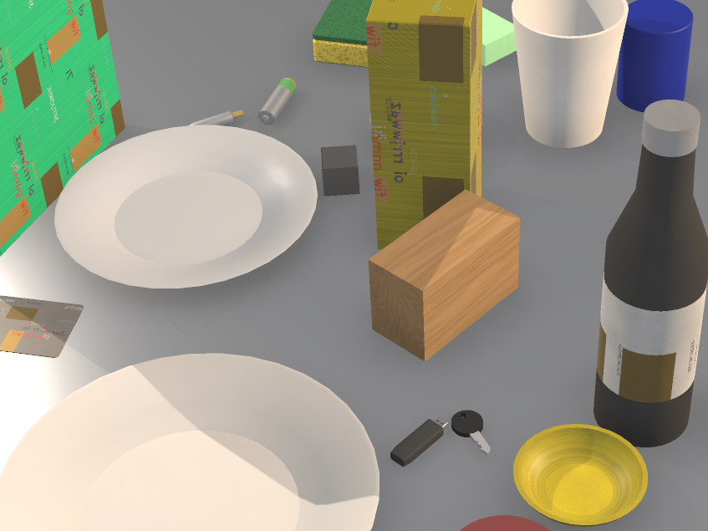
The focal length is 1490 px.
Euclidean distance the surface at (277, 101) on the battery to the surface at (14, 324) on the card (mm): 303
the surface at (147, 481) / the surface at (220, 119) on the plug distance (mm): 384
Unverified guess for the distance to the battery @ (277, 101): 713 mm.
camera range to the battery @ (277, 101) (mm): 1222
